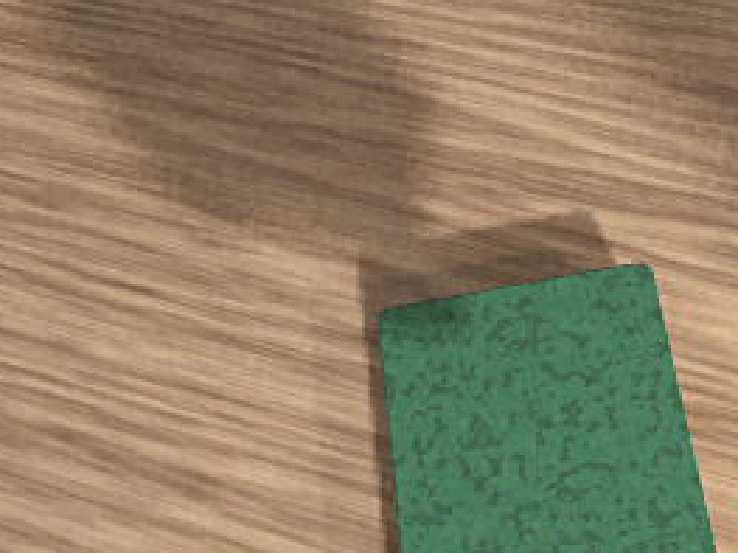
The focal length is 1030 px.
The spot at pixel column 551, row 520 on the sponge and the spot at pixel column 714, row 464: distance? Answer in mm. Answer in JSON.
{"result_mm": 62}
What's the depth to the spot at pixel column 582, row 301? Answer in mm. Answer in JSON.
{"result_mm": 256}
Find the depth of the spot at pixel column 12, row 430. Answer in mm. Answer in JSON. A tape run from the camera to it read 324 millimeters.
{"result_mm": 324}
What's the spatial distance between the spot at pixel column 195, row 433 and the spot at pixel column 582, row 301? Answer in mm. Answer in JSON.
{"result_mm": 124}
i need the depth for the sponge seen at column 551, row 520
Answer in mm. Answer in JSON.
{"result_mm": 231}
